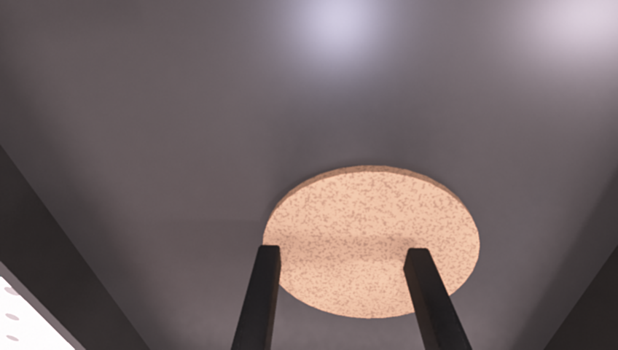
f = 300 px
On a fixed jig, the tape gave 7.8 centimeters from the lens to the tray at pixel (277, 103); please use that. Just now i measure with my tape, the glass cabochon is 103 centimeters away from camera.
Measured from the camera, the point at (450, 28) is 6.5 centimeters away.
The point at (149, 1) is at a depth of 6.7 centimeters.
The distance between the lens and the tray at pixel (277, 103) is 7.8 centimeters.
